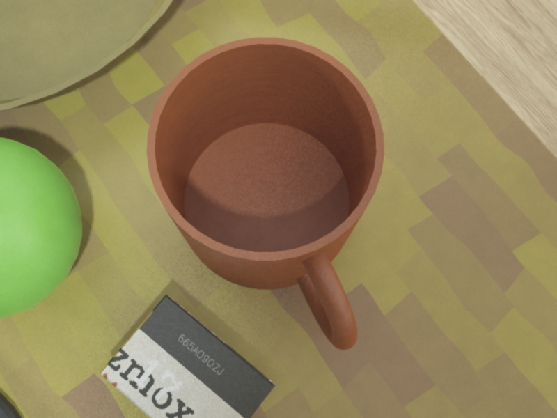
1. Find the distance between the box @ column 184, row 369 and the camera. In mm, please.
Around 254 mm.
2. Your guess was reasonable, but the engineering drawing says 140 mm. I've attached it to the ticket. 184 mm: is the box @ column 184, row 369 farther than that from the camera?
No.
